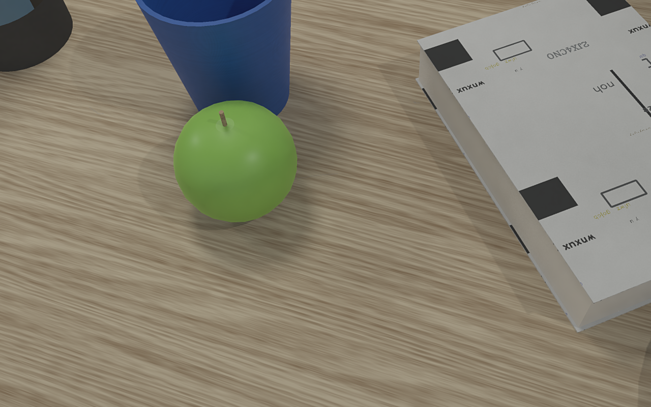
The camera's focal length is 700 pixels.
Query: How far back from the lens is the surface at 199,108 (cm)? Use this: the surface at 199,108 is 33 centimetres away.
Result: 33 cm
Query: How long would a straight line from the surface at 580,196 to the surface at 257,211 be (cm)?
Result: 12.7 cm
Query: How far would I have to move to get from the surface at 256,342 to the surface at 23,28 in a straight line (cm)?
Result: 20.5 cm
